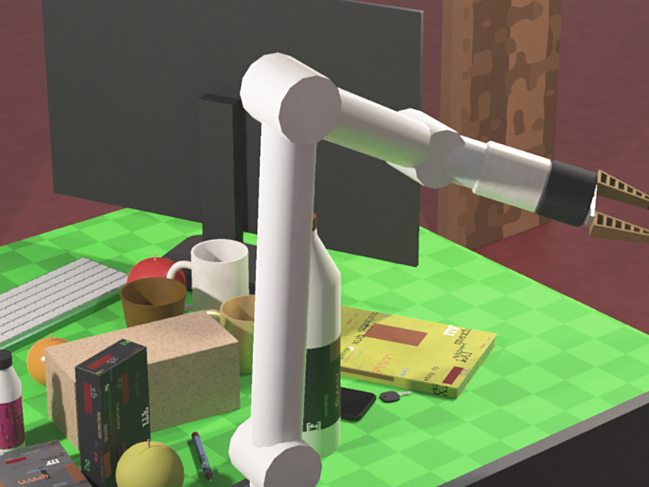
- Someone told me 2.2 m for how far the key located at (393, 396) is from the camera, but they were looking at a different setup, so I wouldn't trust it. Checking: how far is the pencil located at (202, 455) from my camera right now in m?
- Around 2.5 m.
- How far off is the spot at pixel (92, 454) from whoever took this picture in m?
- Its depth is about 2.4 m.
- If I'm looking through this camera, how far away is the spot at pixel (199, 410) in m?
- Depth: 2.5 m.
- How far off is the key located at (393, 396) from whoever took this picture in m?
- Looks like 2.6 m.
